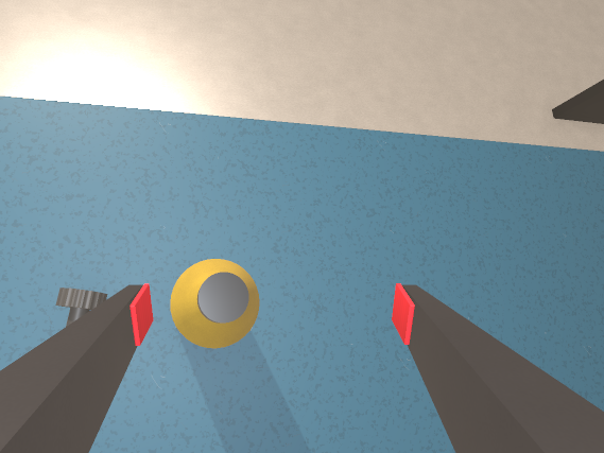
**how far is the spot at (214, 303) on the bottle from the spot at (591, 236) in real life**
roughly 554 millimetres

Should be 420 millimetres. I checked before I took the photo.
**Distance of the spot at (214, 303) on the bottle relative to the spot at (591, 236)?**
The stated value is 420 millimetres.

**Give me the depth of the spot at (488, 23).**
That's 1199 millimetres.

